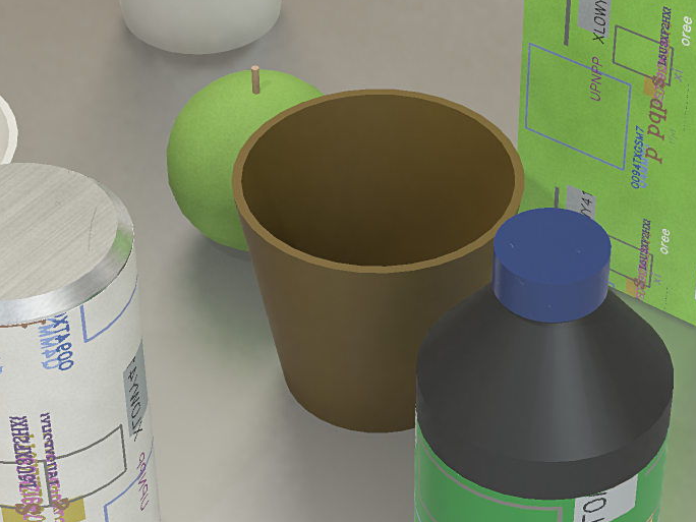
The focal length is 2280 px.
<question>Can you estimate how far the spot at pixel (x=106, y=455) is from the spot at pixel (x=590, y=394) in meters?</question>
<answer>0.145</answer>
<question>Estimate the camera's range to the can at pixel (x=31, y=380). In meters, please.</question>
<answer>0.612</answer>
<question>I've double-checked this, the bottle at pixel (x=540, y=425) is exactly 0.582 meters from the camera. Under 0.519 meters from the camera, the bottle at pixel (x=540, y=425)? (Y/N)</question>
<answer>N</answer>
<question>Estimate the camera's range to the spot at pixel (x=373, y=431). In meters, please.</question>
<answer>0.73</answer>
